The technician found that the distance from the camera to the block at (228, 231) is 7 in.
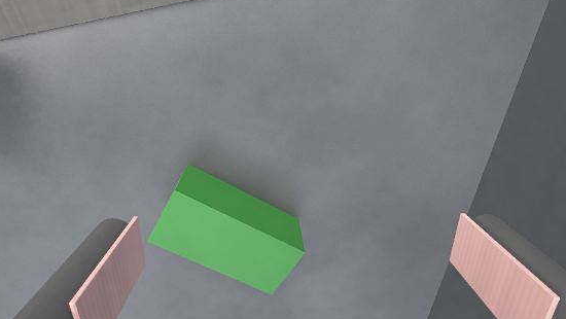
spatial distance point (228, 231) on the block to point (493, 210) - 55 in
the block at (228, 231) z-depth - 7 in
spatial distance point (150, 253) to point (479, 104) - 9 in
